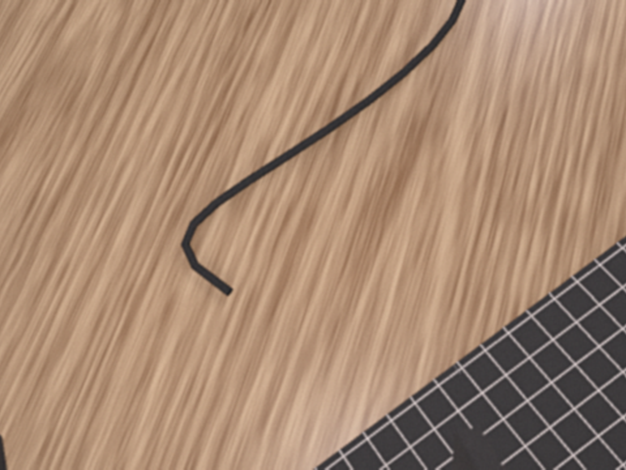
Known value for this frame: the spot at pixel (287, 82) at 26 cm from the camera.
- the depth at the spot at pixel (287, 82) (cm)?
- 26 cm.
